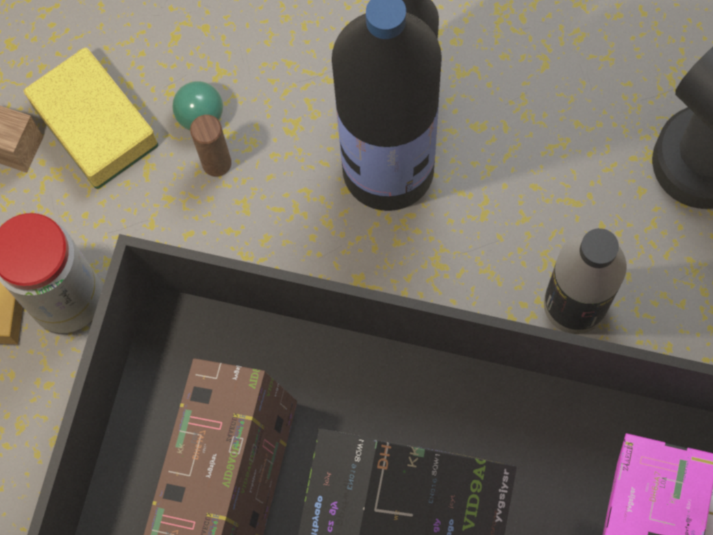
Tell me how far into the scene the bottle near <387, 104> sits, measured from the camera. The camera sees the bottle near <387, 104> at a depth of 43.4 inches.
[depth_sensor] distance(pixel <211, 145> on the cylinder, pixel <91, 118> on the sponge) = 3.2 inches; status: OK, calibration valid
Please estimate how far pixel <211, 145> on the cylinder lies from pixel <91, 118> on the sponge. The 3D distance between pixel <211, 145> on the cylinder and pixel <91, 118> on the sponge comes to 3.2 inches.
